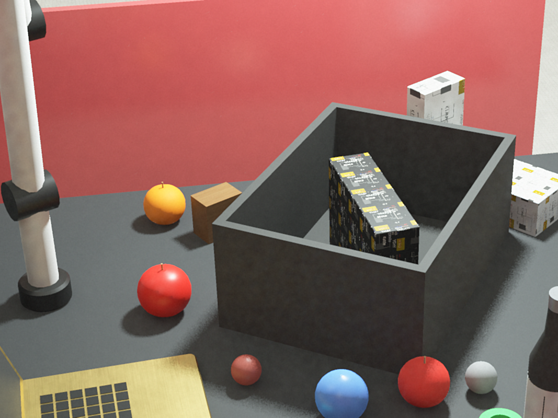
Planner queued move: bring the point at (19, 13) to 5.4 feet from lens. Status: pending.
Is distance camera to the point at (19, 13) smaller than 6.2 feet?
yes
